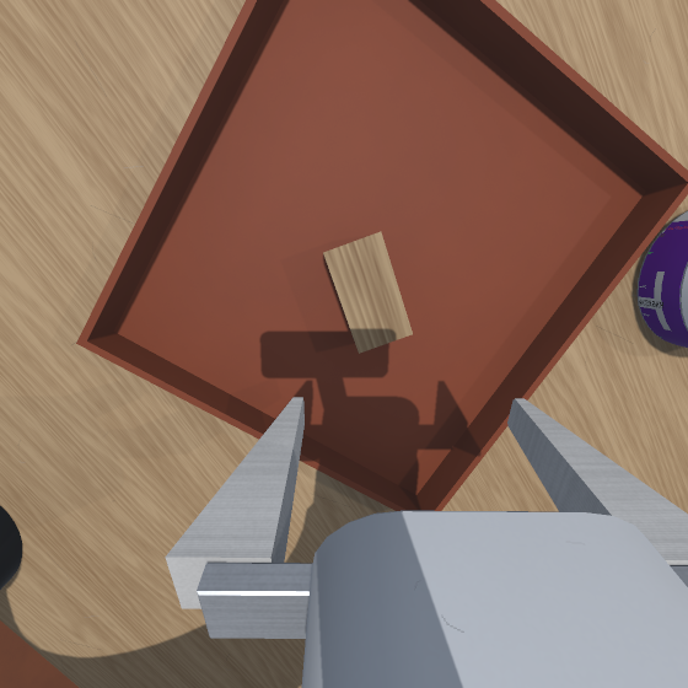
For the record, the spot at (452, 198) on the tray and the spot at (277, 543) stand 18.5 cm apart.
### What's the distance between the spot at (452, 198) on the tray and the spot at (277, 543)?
Based on your figure, 18.5 cm.

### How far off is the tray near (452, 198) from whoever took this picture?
The camera is 19.4 cm from the tray near (452, 198).

